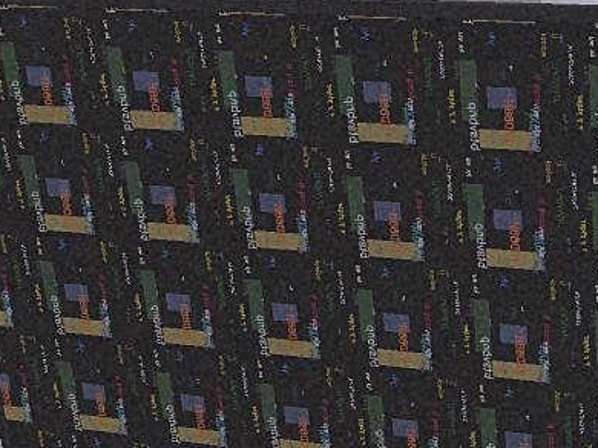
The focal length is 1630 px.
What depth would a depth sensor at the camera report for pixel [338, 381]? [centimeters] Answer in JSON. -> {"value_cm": 110}
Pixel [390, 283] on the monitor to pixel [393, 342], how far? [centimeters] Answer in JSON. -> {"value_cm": 4}
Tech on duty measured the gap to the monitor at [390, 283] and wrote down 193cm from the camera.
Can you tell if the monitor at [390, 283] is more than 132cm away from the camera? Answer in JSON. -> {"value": true}
